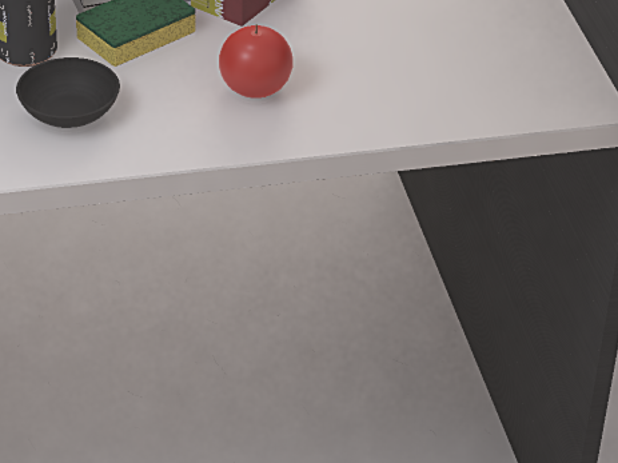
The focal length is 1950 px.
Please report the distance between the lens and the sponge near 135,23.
2.02 m
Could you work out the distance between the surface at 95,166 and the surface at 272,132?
0.18 m
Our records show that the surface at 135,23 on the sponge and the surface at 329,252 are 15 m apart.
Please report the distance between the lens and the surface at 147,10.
2.04 m
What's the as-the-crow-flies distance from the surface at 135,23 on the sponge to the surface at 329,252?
Roughly 0.86 m. The 15 m figure must have the wrong number or unit.
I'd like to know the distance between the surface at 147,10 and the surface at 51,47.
0.11 m
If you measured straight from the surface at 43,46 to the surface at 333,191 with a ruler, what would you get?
0.99 m
